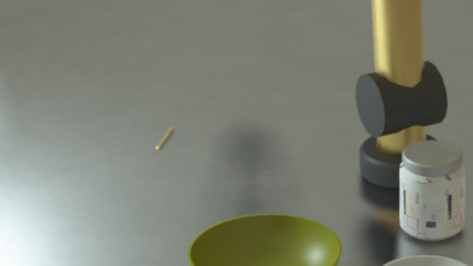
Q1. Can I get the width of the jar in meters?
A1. roughly 0.08 meters

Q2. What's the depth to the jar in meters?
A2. roughly 2.11 meters

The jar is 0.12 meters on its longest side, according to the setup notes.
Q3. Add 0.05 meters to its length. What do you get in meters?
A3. 0.17 meters

